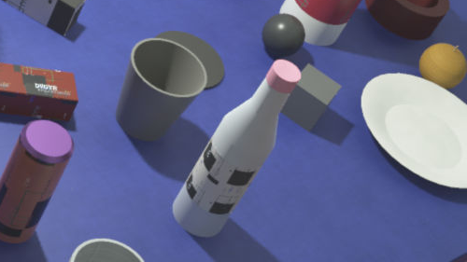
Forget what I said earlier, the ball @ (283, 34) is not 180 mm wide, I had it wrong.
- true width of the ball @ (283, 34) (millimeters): 54
